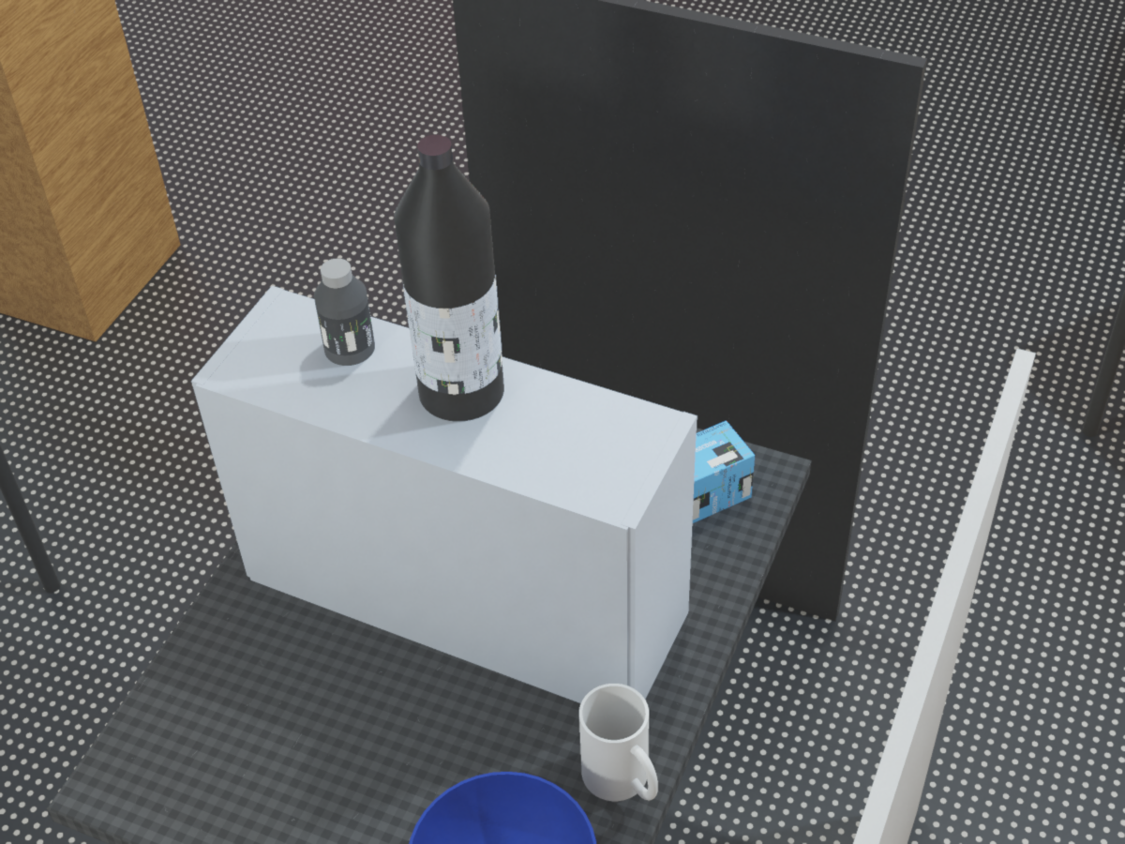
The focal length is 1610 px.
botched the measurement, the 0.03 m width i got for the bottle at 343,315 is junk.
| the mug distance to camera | 1.63 m |
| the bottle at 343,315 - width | 0.05 m |
